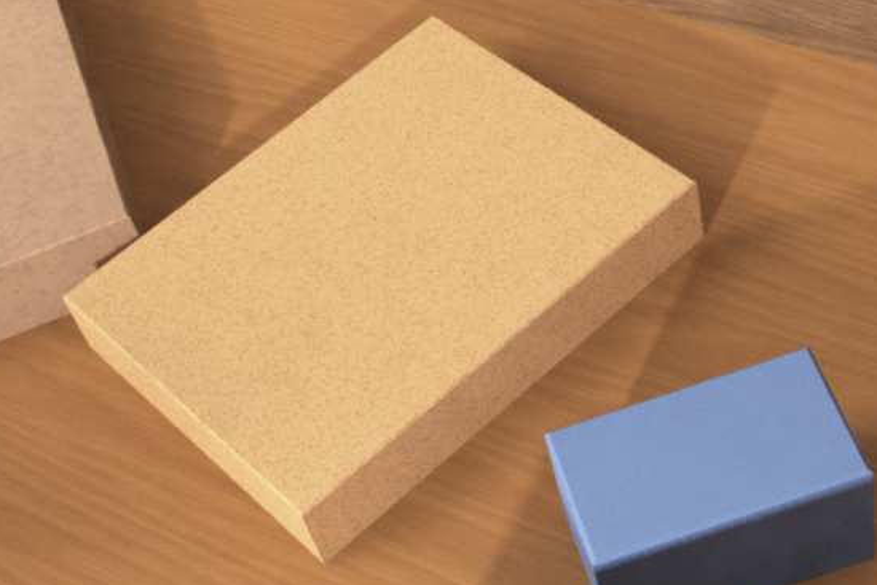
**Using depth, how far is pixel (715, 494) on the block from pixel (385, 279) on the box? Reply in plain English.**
My estimate is 149 mm.

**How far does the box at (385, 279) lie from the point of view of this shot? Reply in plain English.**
It's about 607 mm away.

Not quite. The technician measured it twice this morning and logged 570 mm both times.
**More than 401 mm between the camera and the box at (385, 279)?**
yes

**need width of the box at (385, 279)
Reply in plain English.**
164 mm

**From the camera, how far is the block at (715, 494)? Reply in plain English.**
The camera is 481 mm from the block at (715, 494).

